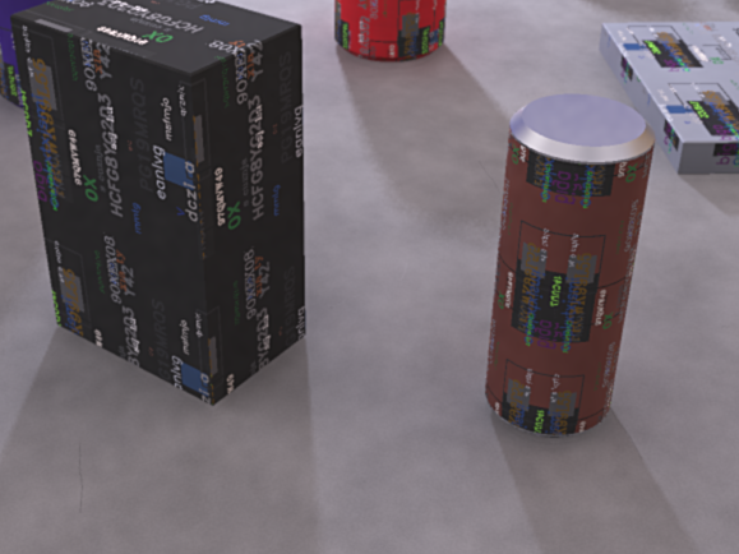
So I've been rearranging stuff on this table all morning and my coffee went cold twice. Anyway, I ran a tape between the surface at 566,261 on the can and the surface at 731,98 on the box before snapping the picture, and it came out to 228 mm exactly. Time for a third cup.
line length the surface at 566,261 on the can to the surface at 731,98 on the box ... 228 mm
